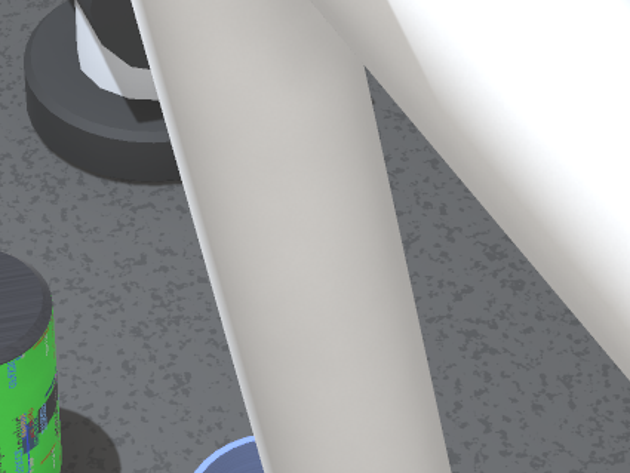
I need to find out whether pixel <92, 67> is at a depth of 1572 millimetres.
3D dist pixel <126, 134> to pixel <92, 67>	46 millimetres.
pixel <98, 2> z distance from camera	1047 millimetres.
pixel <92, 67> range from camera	1135 millimetres.
